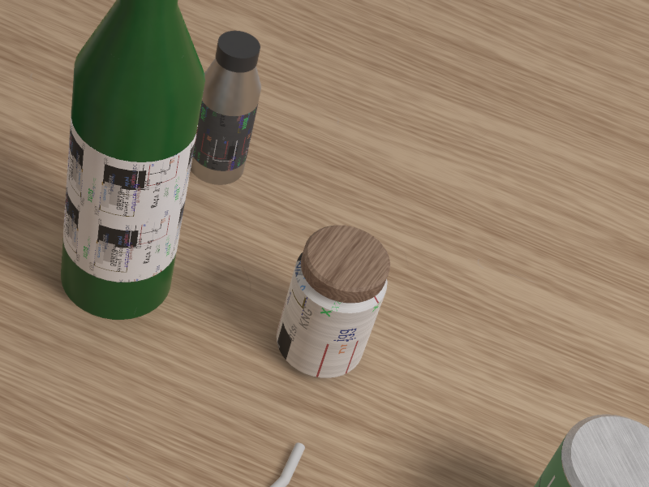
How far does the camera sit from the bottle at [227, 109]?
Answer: 34.3 inches
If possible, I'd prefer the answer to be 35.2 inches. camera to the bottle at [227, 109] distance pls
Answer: 34.3 inches
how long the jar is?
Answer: 4.2 inches
